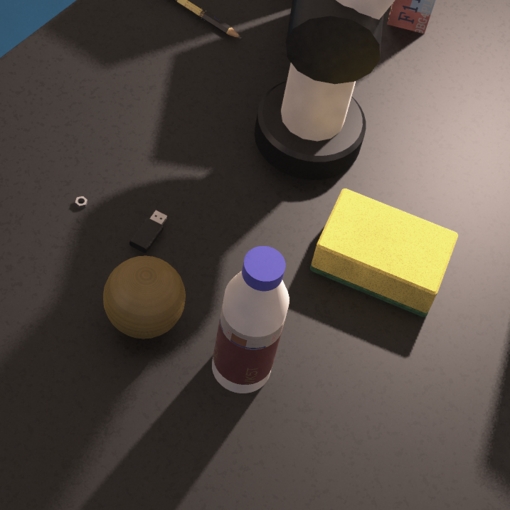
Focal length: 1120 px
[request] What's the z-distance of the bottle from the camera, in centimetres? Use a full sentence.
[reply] The z-distance from the camera to the bottle is 81.9 centimeters.
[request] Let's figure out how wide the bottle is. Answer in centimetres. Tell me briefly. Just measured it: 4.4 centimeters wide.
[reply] The width across the bottle works out to 4.4 centimeters.
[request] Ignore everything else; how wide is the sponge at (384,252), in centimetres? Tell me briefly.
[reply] The true width of the sponge at (384,252) is 10 centimeters.
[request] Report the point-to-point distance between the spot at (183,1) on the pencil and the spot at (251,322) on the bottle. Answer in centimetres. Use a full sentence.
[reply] The spot at (183,1) on the pencil and the spot at (251,322) on the bottle are 41.7 centimeters apart.
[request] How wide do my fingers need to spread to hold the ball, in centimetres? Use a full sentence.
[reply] The physical width of the ball comes out to 6 centimeters.
